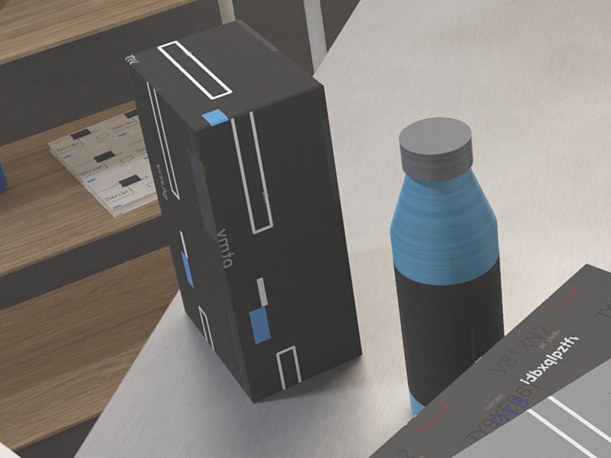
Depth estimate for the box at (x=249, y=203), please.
568 mm.
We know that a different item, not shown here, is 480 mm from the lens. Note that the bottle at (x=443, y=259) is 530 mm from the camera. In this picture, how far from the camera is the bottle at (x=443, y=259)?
No need to estimate: it's 530 mm.
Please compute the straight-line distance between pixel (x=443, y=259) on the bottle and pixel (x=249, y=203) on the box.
Straight line: 94 mm.
